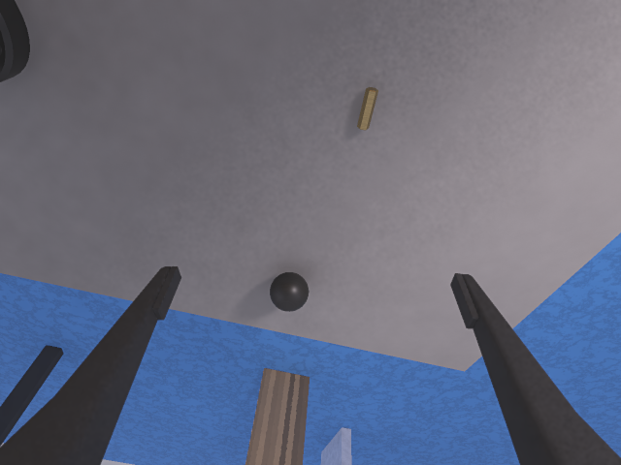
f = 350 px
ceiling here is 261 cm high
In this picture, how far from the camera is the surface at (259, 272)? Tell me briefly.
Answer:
Looks like 39.5 cm.
